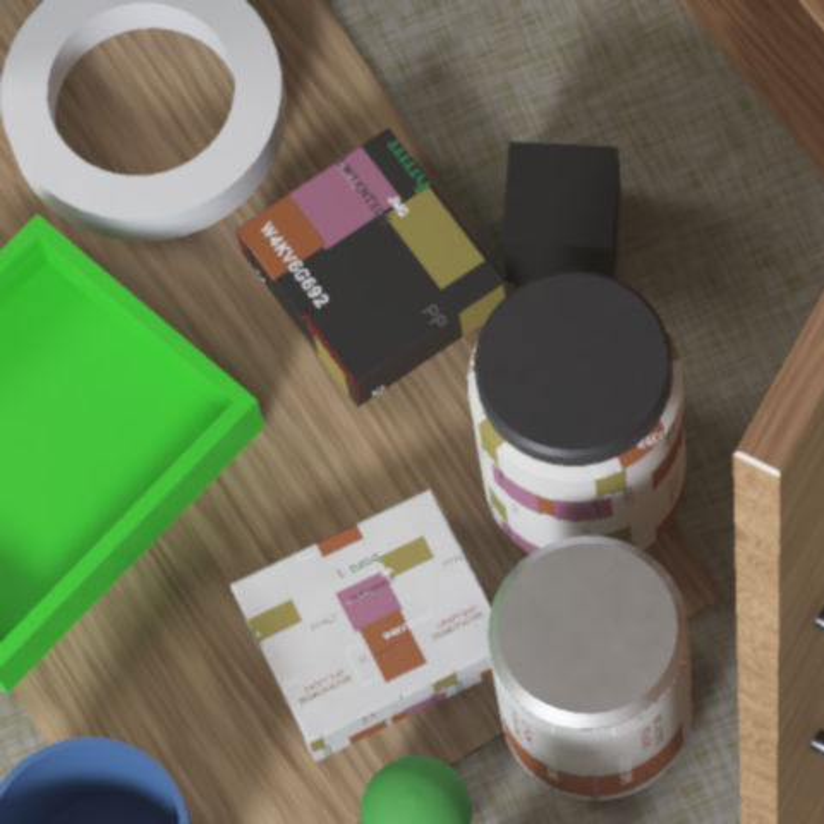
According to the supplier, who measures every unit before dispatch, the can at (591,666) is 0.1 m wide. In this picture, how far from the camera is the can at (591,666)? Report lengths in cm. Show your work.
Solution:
Actual span = 10.0 cm (your figure)
Opposite edges: (494, 677), (689, 659)
Span in the image = √((689 − 494)² + (677 − 659)²) = 196 px
Focal length ≈ 4750 px
Depth = focal length × actual span ÷ span in the image = 4750 × 10.0 ÷ 196 = 242.3 cm
